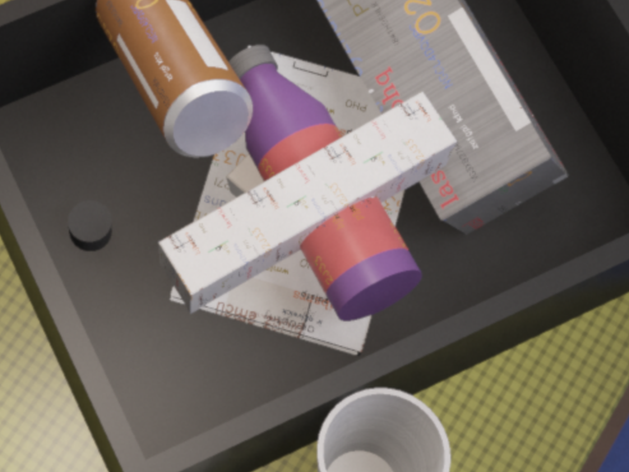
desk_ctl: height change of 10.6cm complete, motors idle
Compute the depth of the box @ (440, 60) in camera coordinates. 105.4cm
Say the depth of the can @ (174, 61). 94.5cm
